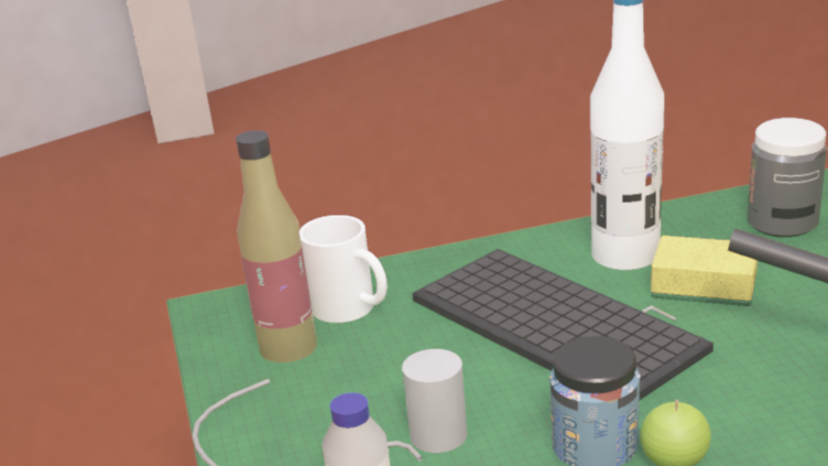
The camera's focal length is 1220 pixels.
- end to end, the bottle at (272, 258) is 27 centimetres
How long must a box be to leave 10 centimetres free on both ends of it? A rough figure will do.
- 47 centimetres
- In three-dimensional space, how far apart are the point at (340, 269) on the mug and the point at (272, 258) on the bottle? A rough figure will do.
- about 12 centimetres
